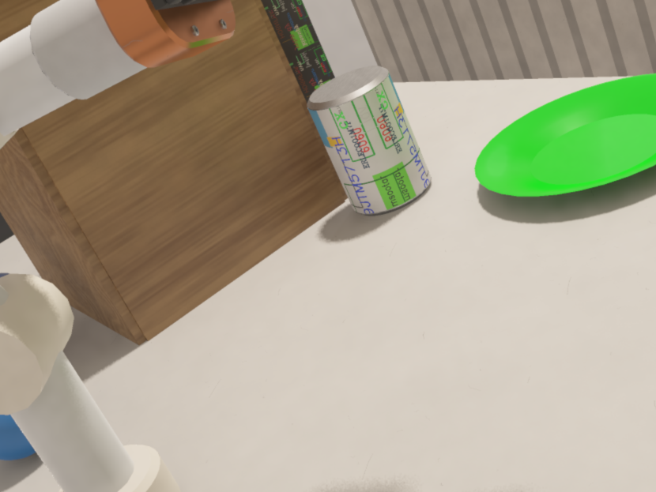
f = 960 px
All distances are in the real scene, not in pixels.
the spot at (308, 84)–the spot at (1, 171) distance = 33.3 centimeters
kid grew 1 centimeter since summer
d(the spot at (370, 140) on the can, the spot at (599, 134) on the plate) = 18.5 centimeters
